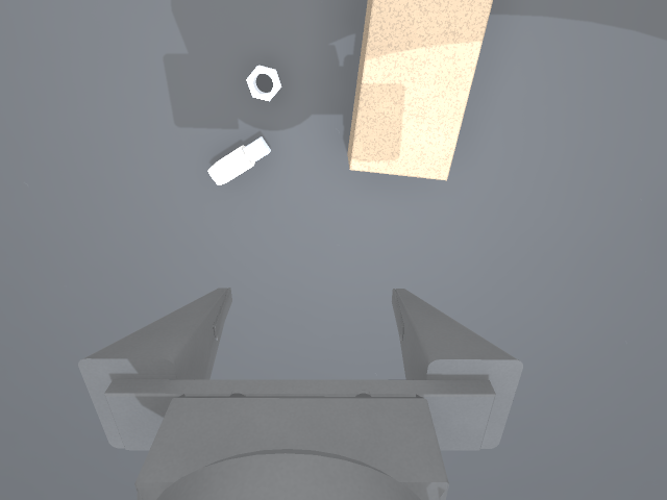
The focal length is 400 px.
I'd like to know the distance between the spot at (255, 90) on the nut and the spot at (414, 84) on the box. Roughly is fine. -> 10 cm.
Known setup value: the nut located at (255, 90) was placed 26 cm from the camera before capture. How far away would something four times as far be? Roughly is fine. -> 104 cm.
